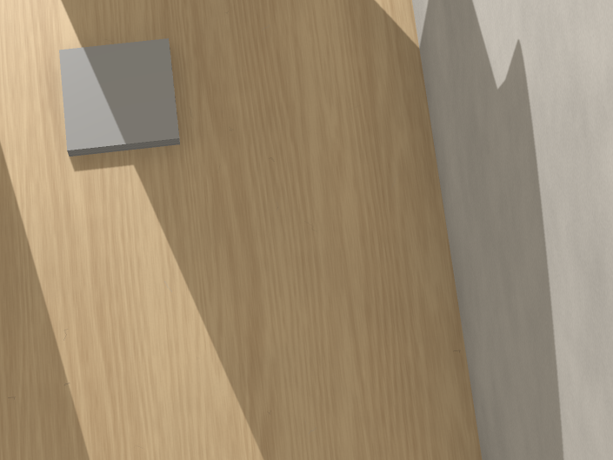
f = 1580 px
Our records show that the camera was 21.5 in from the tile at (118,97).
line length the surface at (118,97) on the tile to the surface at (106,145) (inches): 0.7
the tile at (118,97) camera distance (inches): 21.5
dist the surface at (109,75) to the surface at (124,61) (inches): 0.3
